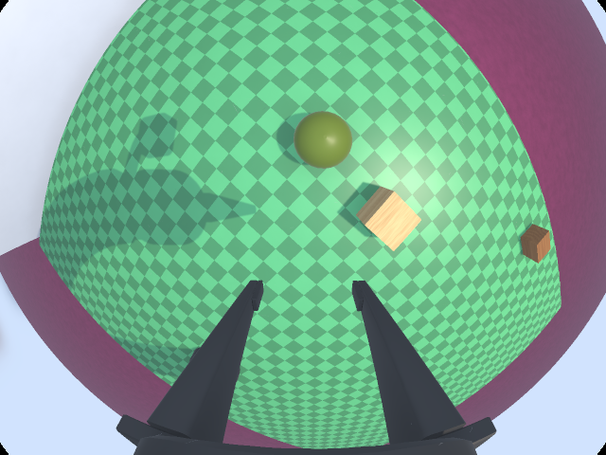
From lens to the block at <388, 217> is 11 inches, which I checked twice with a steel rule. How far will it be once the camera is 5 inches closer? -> 6 inches
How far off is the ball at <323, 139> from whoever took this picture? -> approx. 9.4 inches
